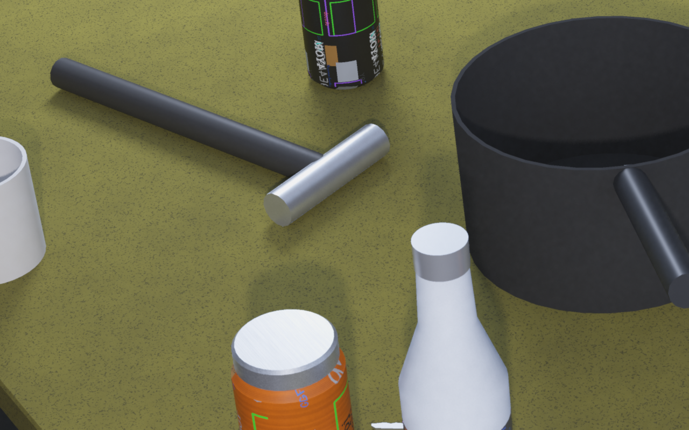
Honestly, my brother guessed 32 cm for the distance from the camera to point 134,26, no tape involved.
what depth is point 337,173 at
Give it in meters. Seen from the camera, point 337,173 lies at a depth of 1.66 m.
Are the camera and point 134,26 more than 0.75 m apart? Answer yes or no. yes
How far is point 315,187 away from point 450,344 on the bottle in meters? Measured in 3D, the distance from point 450,344 on the bottle to point 315,187 is 0.44 m.
